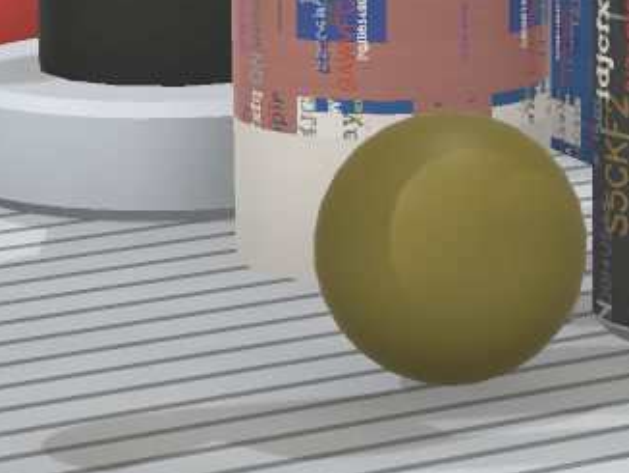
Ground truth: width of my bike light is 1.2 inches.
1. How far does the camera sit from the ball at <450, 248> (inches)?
Roughly 40.3 inches.
